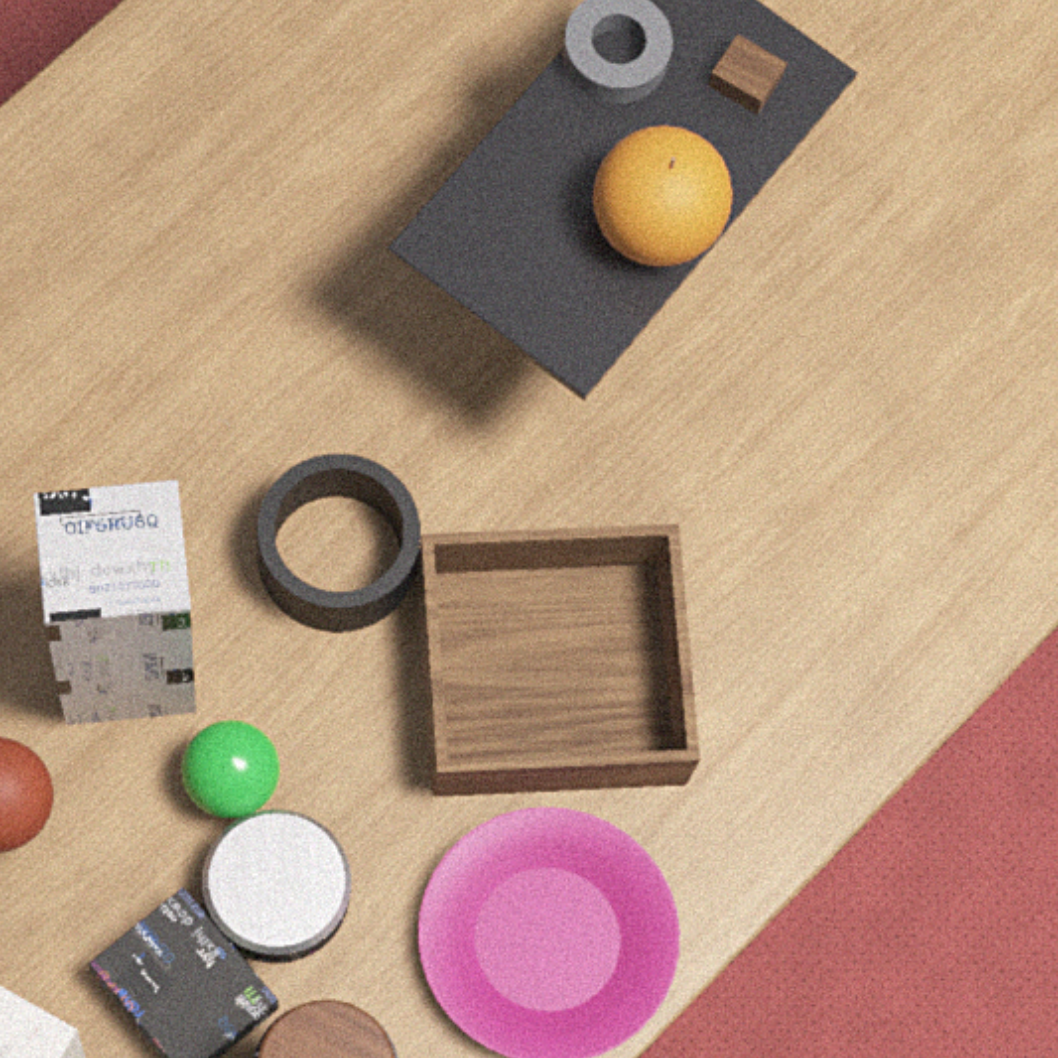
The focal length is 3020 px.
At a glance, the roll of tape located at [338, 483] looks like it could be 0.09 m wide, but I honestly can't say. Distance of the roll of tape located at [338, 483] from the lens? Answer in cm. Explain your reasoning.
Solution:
Actual span ≈ 9.3 cm
Edges: (259, 542), (419, 542)
Apparent span = 419 − 259 = 160 px
Depth = focal length × actual span ÷ apparent span = 3020 × 9.3 ÷ 160 = 175.5 cm
